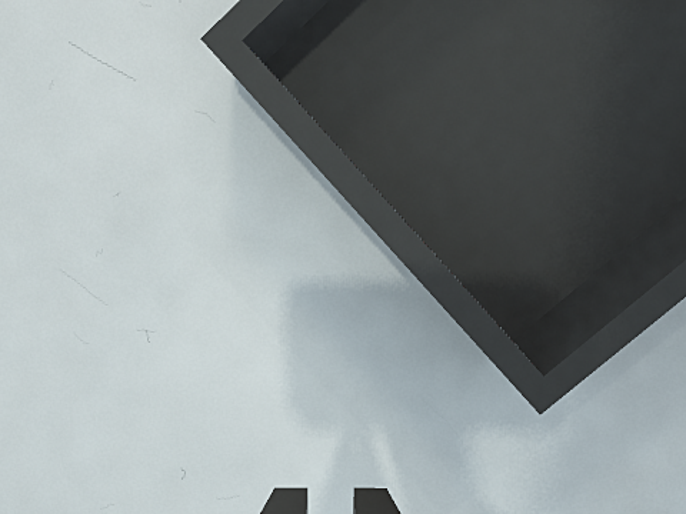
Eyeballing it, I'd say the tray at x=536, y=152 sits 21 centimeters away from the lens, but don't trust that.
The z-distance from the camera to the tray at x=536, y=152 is 17 centimeters.
